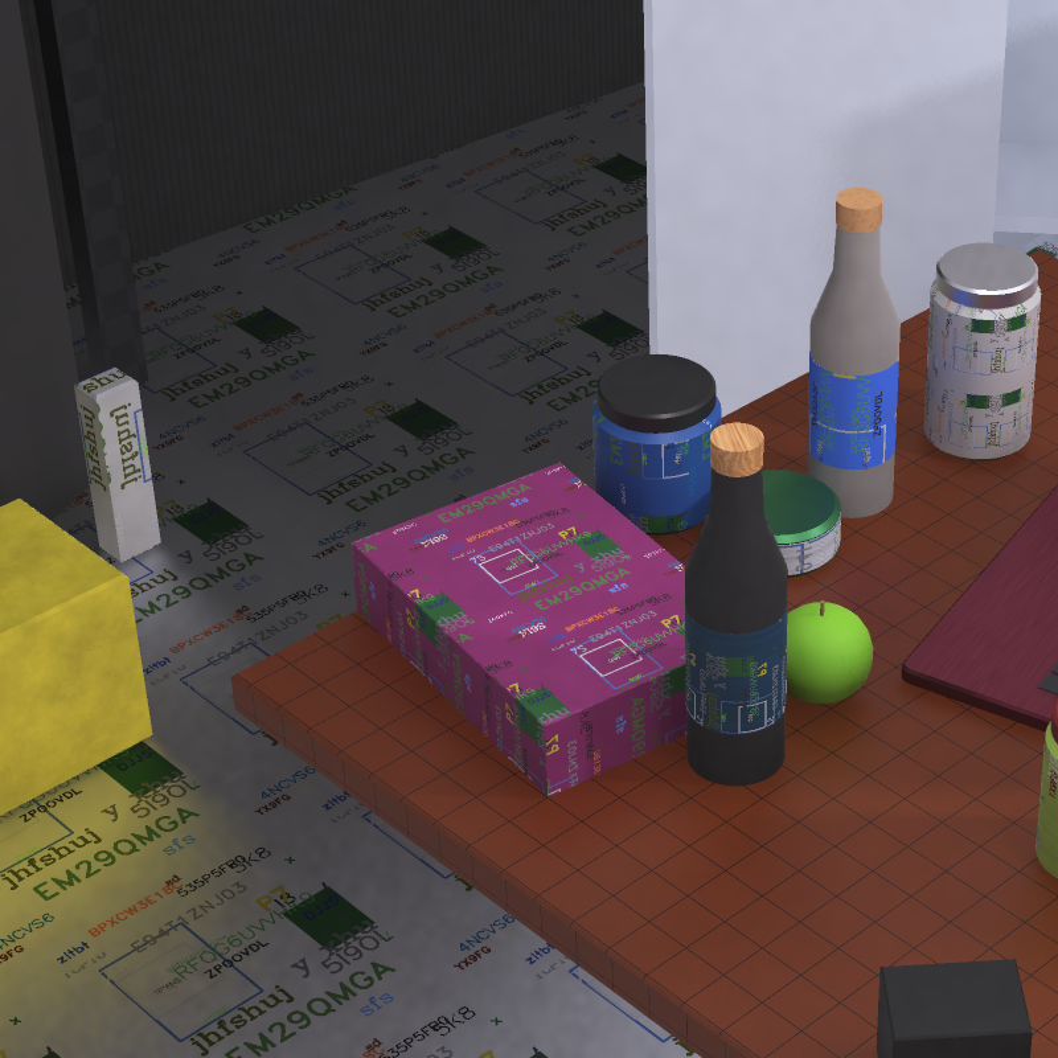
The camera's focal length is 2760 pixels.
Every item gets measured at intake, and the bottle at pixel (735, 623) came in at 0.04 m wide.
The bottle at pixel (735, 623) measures 0.04 m across.
